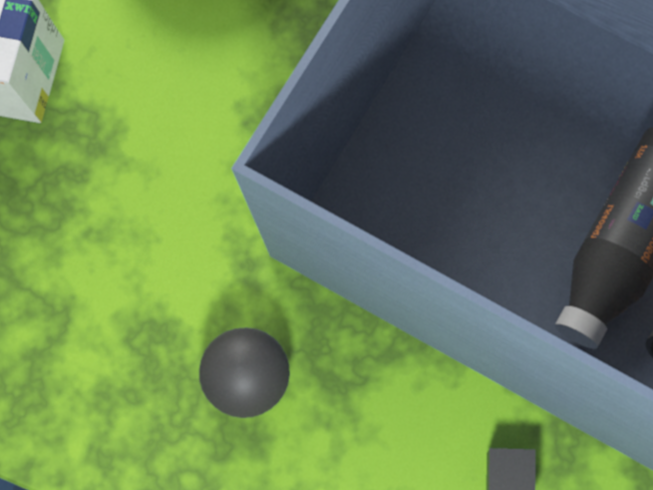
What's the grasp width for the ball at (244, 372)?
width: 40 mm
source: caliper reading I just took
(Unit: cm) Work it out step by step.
True size = 4.0 cm (from the question)
Answer: 4.0 cm
